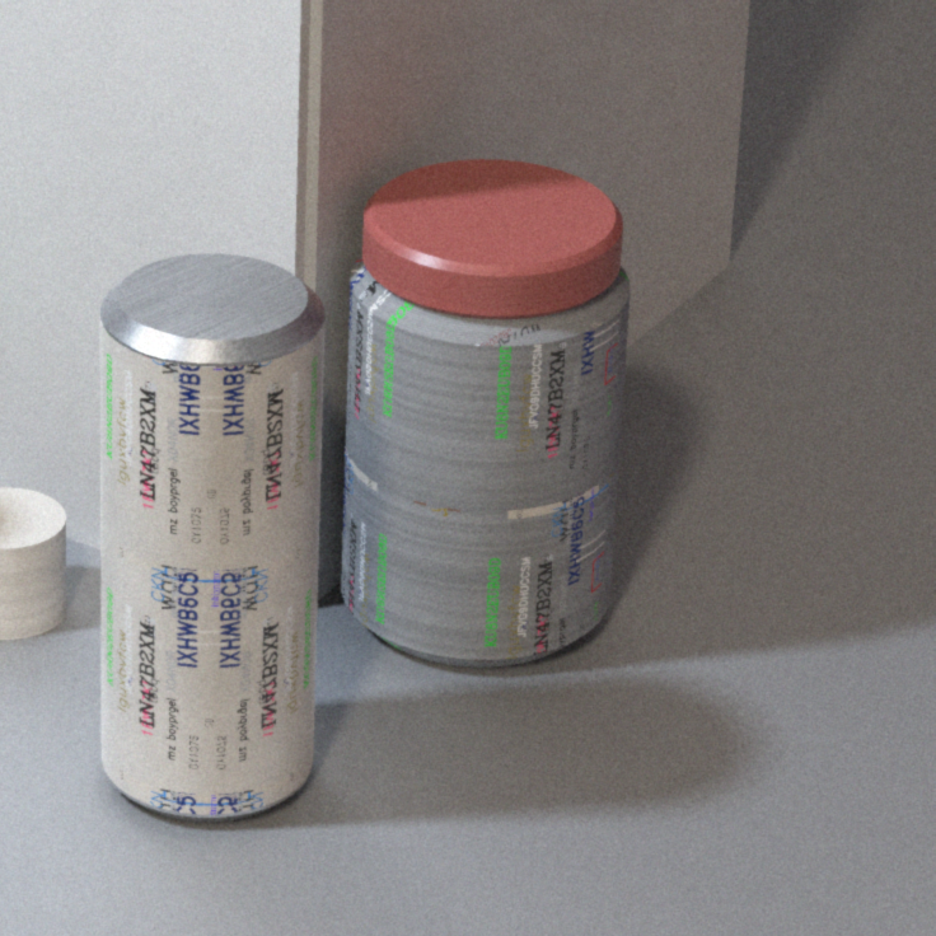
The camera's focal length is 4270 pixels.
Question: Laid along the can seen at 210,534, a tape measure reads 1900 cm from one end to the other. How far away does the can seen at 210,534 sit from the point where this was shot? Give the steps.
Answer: 1900 cm can't be right, so I'll go by the picture.
True span ≈ 14.0 cm
Edge pixels: (212, 253), (212, 820)
Apparent span = 820 − 253 = 567 px
Distance from the camera = focal length × true span / apparent span = 4270 × 14.0 / 567 = 105.4 cm
